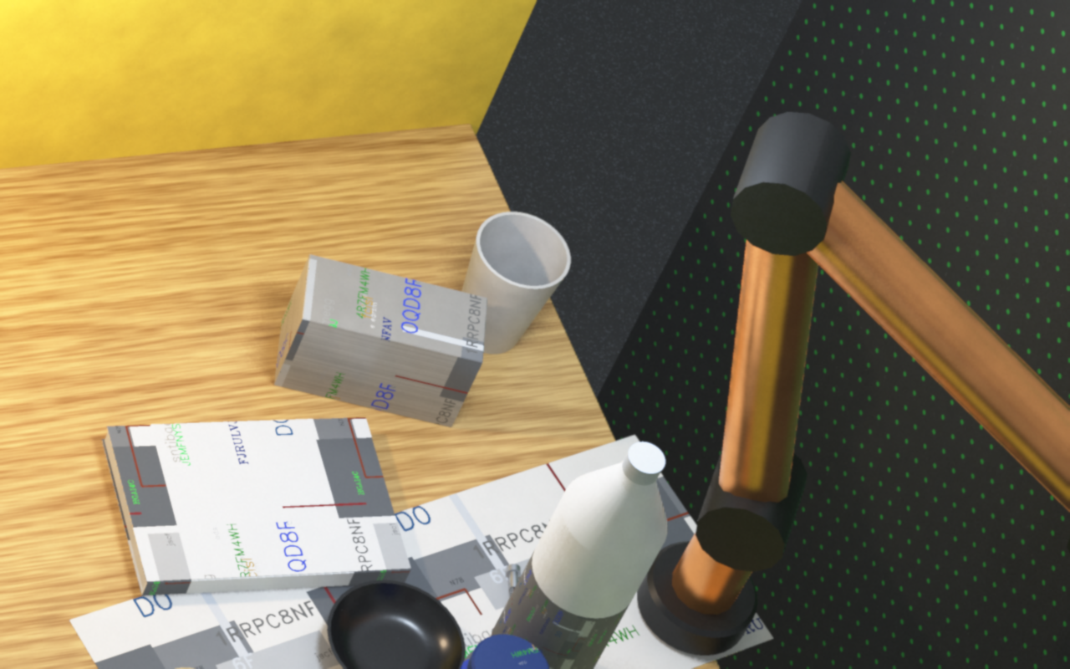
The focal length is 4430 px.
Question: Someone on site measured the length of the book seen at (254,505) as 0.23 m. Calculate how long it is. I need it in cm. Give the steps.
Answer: True size ≈ 23.0 cm (as stated)
No estimate is needed, so the answer is 23.0 cm.
